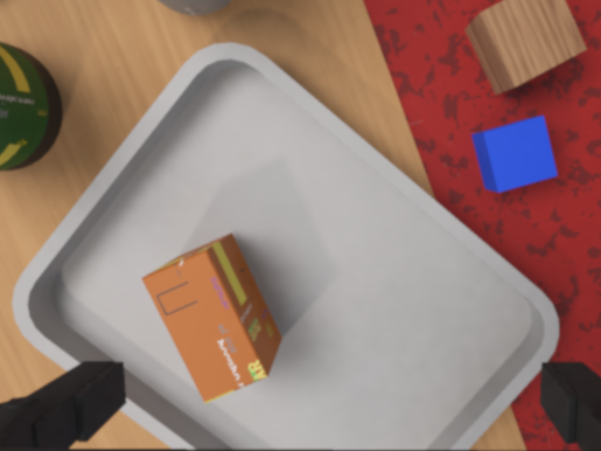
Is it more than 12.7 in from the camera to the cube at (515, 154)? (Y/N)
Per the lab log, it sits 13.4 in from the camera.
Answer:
Y
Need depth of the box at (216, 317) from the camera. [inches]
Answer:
12.9 in
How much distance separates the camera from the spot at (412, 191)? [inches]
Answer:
13.8 in
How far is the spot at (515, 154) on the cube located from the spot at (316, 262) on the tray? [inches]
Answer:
5.5 in
